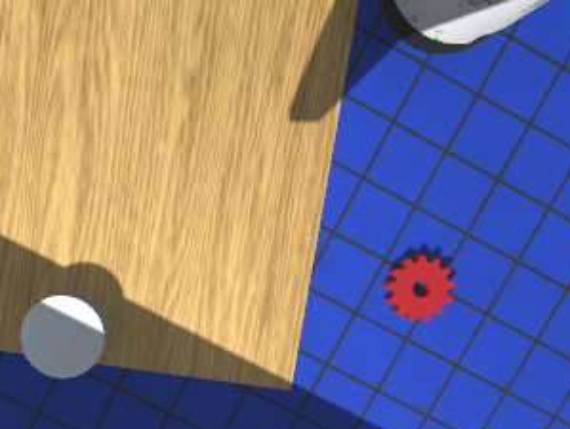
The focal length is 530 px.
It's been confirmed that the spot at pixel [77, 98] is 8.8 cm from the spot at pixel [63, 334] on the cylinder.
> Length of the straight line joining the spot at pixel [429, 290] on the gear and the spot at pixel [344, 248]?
approximately 3.6 cm
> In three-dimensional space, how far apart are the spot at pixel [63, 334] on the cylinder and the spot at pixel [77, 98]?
8.8 cm
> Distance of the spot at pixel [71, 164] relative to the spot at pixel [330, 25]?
approximately 10.9 cm
